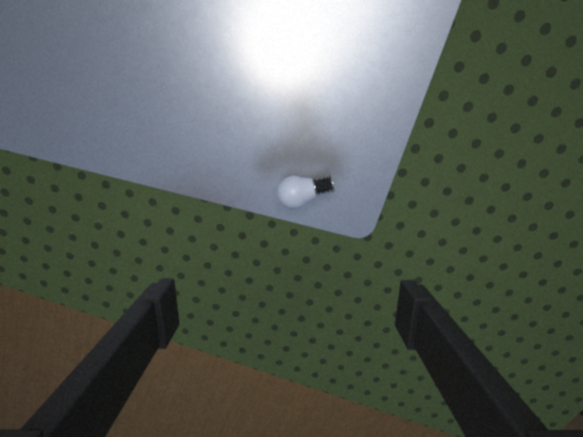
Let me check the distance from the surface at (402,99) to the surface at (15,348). 2072 millimetres.
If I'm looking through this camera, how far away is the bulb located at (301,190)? 251 millimetres.
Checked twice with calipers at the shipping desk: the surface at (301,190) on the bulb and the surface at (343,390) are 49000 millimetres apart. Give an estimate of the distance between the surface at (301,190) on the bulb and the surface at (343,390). It looks closer to 268 millimetres, so I'd double-check that 49000 millimetres.
